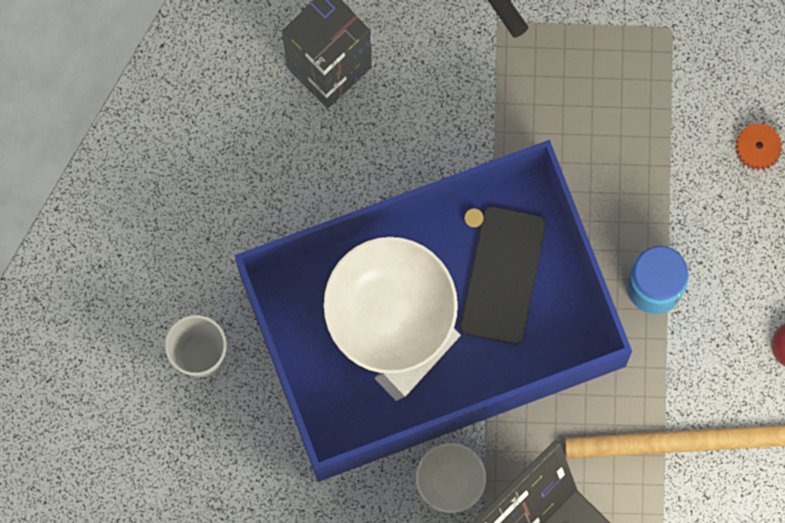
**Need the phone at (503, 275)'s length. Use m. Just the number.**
0.15

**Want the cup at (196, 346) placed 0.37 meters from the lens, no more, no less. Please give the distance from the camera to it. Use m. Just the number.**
4.19

